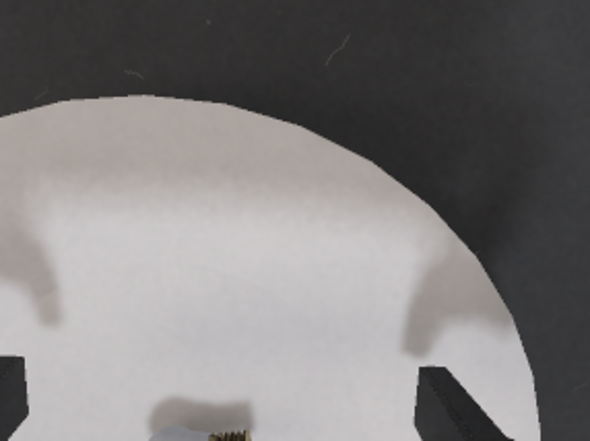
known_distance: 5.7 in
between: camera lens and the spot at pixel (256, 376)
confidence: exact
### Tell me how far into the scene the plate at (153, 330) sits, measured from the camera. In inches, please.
5.5

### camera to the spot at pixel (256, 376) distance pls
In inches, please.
5.7

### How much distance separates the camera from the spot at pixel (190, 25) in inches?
4.8

